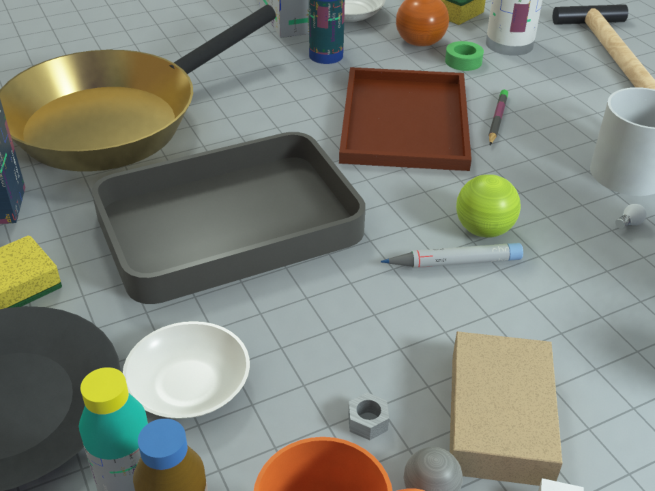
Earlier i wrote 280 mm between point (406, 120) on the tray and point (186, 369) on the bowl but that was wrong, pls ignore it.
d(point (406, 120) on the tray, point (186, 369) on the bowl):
476 mm
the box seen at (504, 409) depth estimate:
664 mm
